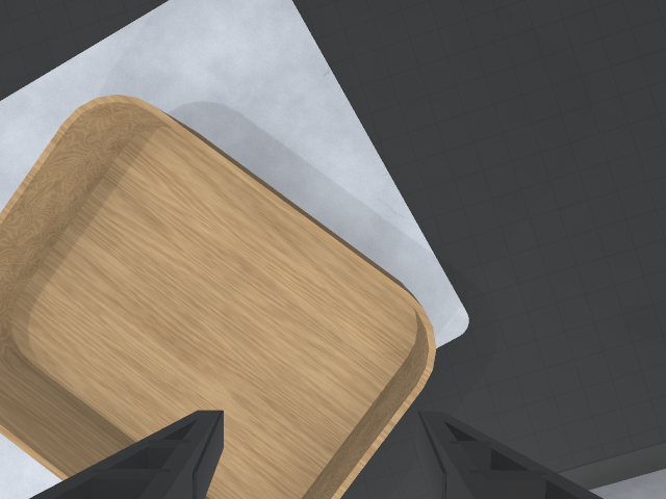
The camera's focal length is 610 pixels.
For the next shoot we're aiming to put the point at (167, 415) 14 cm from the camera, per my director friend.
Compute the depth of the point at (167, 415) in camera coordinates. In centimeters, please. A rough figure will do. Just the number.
42
